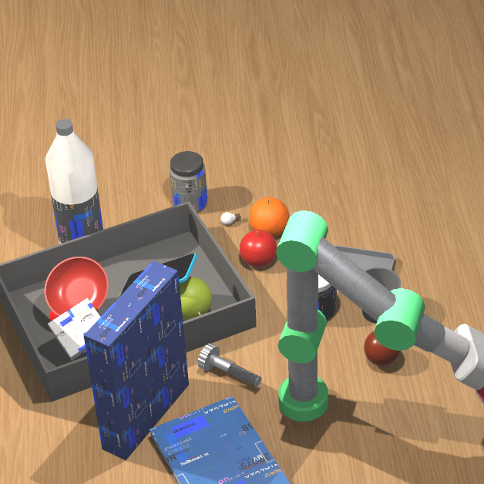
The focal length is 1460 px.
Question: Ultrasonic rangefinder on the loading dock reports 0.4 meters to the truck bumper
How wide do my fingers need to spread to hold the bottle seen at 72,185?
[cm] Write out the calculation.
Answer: Depth ≈ 271.2 cm
Edge pixels: (49, 183), (95, 175)
Size in pixels = √((95 - 49)² + (183 - 175)²) = 47 px
True size = depth · size in pixels / focal length = 271.2 · 47 / 1460 = 8.7 cm
